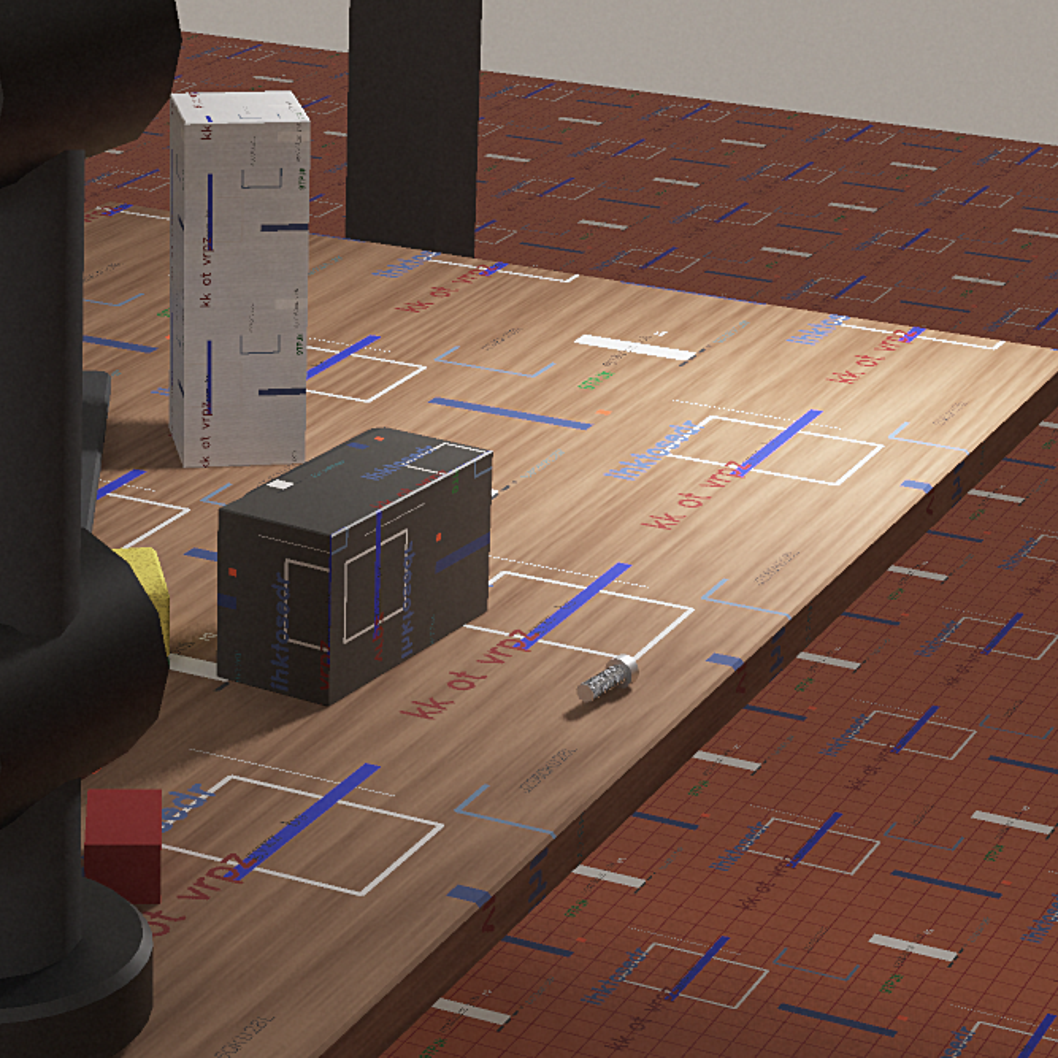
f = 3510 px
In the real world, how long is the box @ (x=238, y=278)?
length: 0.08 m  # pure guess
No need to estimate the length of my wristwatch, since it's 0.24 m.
The span of the box @ (x=238, y=278) along its longest direction is 0.21 m.

